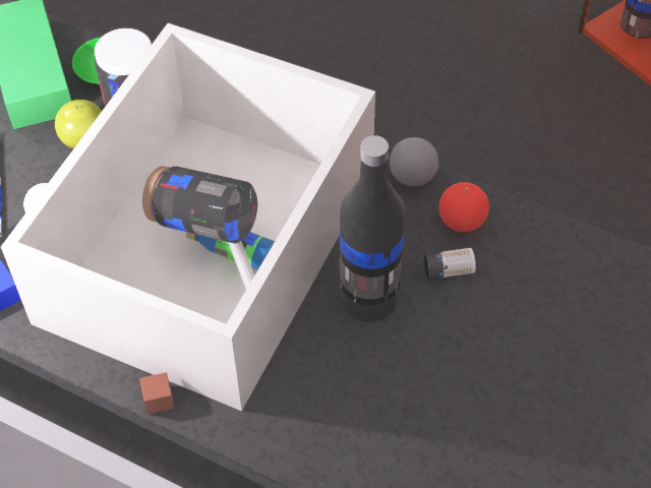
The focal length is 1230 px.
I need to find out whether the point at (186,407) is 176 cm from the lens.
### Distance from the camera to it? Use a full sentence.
Seen from the camera, the point at (186,407) lies at a depth of 150 cm.

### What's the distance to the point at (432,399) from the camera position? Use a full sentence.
The z-distance from the camera to the point at (432,399) is 150 cm.

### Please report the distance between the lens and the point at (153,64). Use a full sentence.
Relative to the camera, the point at (153,64) sits at a depth of 161 cm.

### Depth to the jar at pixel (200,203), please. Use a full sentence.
Seen from the camera, the jar at pixel (200,203) lies at a depth of 152 cm.

